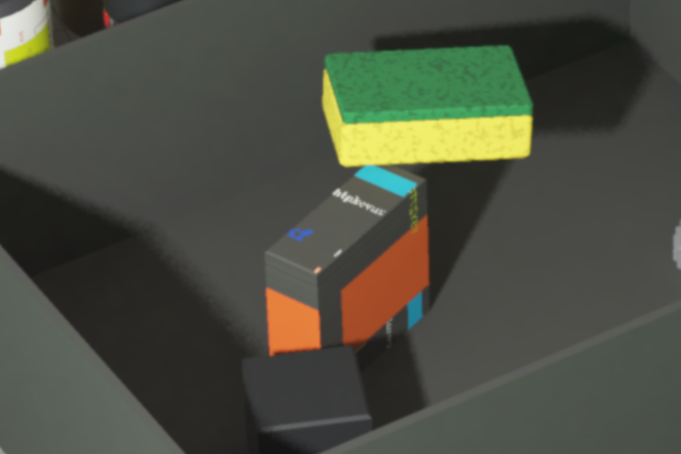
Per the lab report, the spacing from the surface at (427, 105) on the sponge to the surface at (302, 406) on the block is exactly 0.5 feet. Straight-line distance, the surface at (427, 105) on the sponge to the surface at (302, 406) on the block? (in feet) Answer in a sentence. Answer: I'll go with the given 0.5 feet.
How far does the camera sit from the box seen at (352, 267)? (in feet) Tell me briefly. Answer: 6 feet.
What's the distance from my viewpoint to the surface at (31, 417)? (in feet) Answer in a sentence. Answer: The camera is 5.8 feet from the surface at (31, 417).
